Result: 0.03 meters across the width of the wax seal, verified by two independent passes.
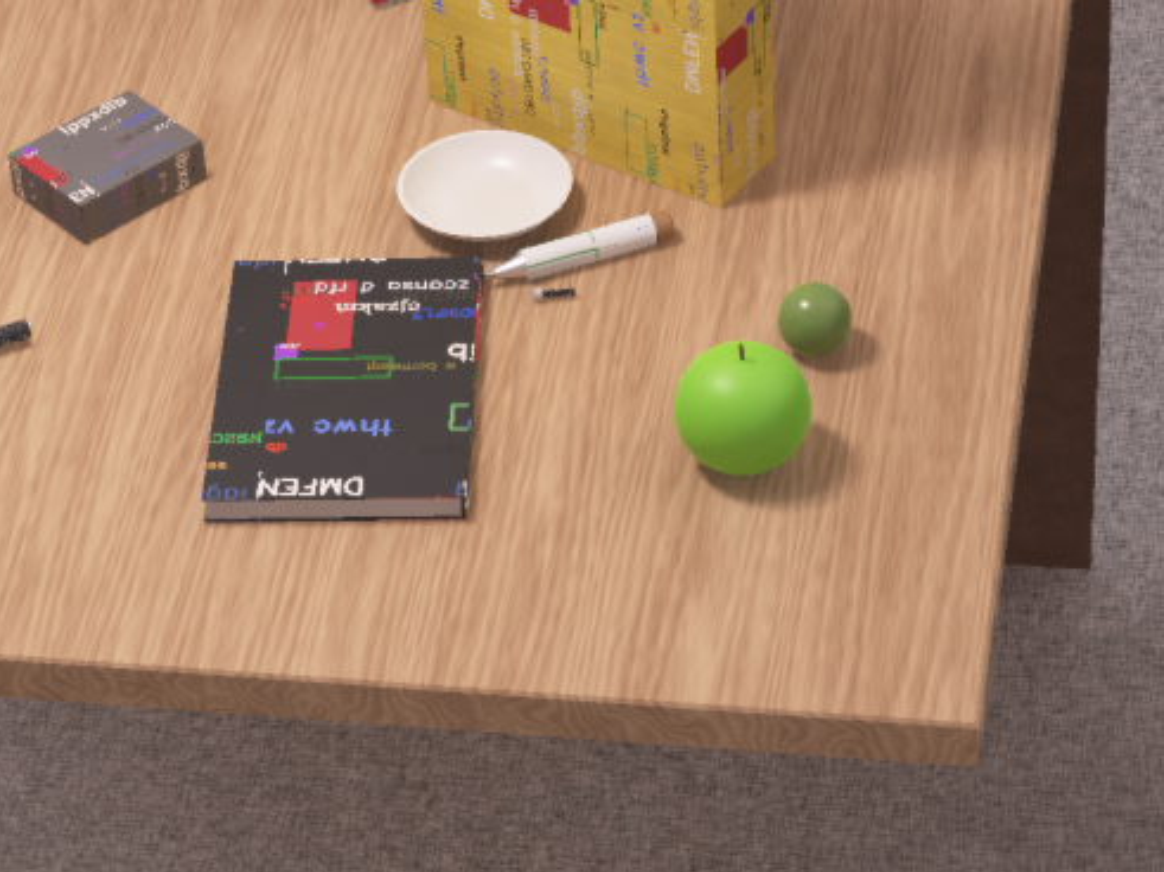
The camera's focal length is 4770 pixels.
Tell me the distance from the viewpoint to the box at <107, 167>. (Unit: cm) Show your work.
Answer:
True span ≈ 9.4 cm
Edges: (33, 207), (181, 126)
Span in pixels = √((181 - 33)² + (207 - 126)²) = 169 px
Depth = focal length · true span / span in pixels = 4770 · 9.4 / 169 = 265.3 cm
